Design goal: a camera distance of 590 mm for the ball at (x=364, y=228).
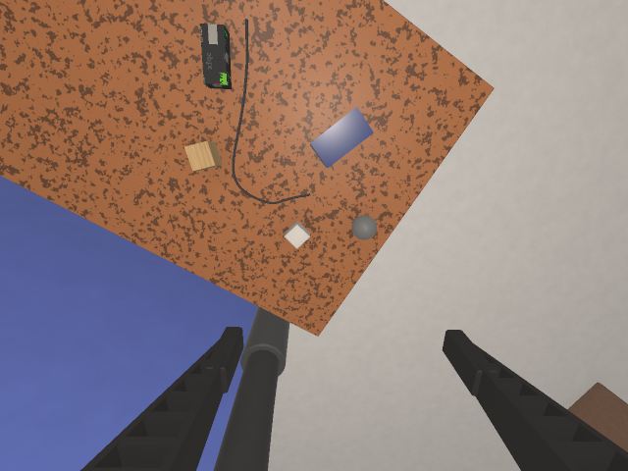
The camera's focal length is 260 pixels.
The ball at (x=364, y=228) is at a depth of 431 mm.
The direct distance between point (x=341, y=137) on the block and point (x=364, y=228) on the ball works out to 144 mm.
